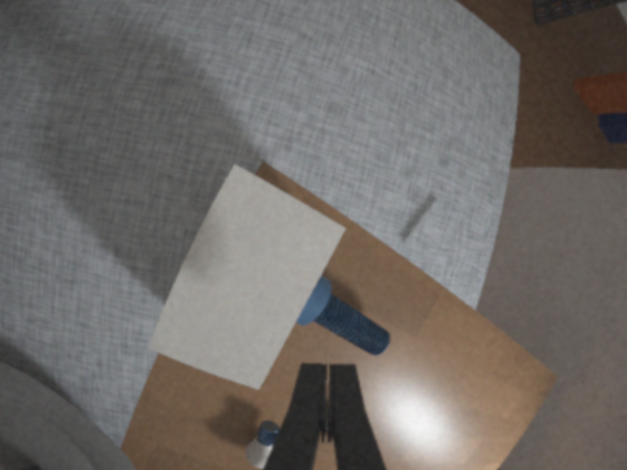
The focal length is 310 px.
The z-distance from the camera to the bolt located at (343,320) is 7 inches.
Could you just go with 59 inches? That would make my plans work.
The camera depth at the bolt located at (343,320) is 7 inches.
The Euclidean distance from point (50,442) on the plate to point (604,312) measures 28 inches.
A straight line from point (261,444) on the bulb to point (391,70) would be 11 inches long.
